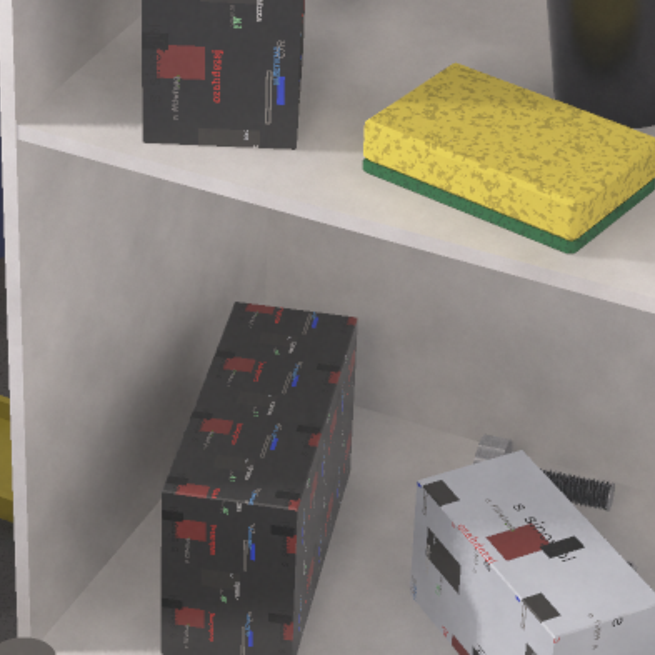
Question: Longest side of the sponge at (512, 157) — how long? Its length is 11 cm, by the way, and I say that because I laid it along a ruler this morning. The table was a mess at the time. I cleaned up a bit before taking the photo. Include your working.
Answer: True size = 11.0 cm (as stated)
Answer: 11.0 cm
